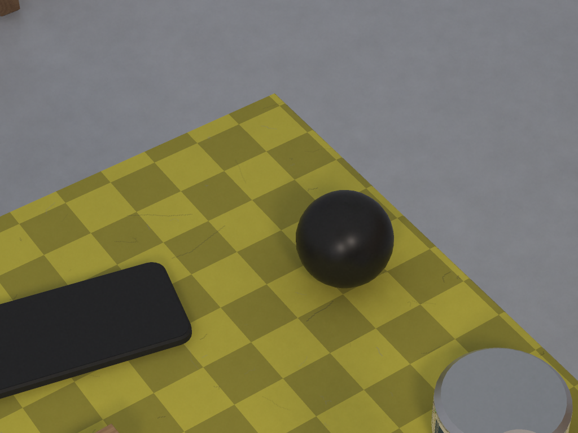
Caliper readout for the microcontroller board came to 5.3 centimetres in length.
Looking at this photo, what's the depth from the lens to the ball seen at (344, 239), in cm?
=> Approximately 100.9 centimeters
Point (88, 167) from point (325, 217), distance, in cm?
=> Approximately 130.8 centimeters
